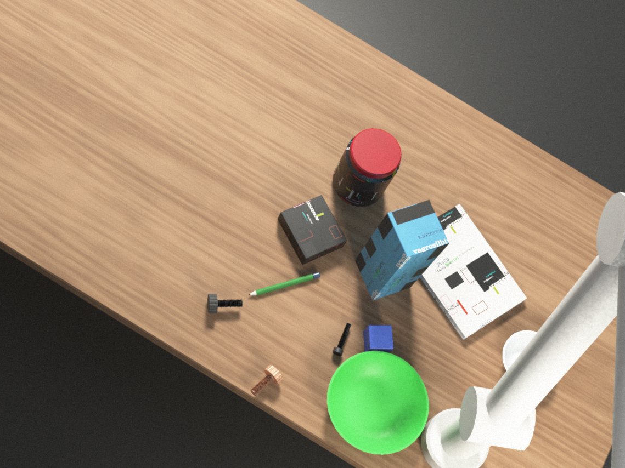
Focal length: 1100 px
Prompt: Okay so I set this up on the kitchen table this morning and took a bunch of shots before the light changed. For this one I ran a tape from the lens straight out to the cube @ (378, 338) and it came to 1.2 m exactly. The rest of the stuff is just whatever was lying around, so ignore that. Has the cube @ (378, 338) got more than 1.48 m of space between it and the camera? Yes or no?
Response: no

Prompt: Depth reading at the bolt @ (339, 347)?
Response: about 1.21 m

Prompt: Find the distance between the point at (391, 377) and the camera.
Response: about 1.21 m

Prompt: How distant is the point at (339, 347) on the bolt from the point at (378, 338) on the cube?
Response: about 0.04 m

